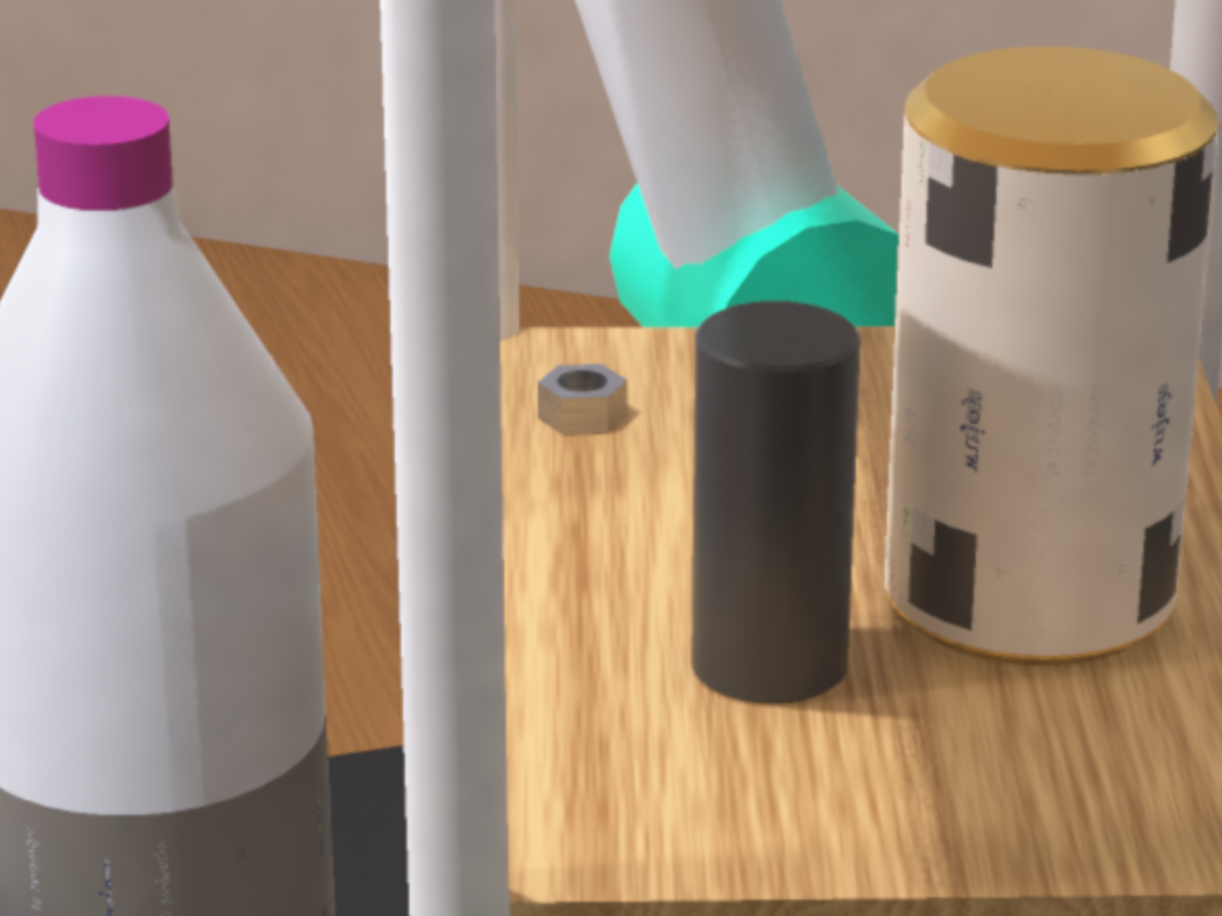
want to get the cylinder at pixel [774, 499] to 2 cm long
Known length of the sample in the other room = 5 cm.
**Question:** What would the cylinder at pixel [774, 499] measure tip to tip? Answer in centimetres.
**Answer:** 8.5

